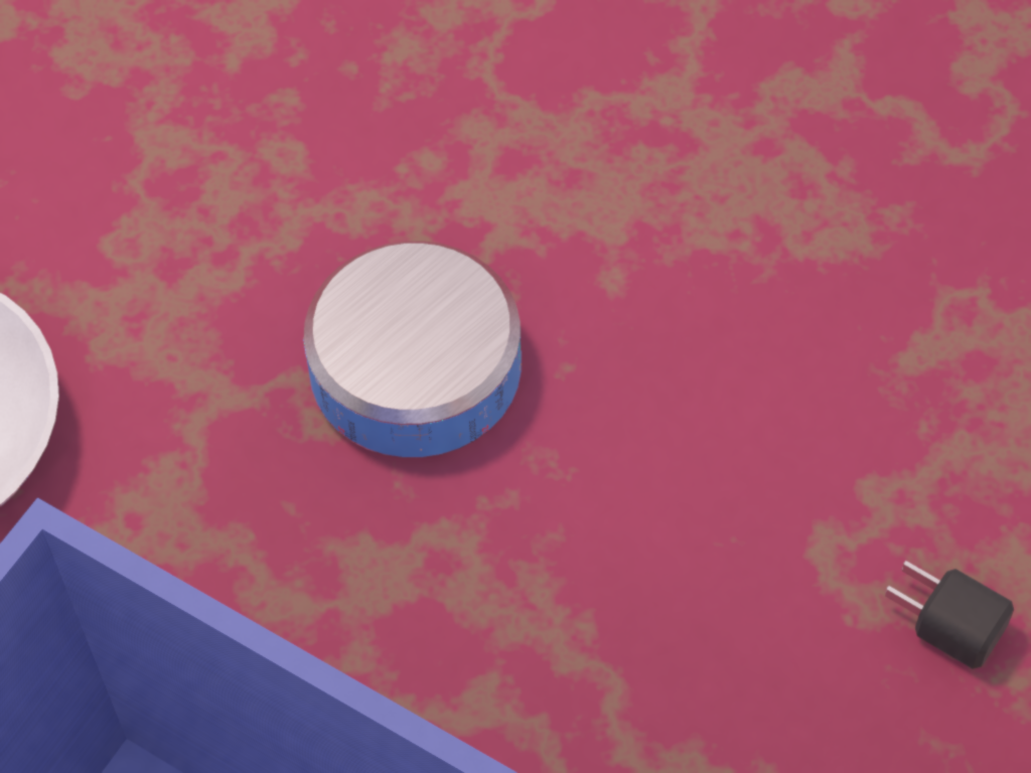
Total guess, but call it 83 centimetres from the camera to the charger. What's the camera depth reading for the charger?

86.1 centimetres

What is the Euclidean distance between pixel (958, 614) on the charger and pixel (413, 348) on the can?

23 centimetres

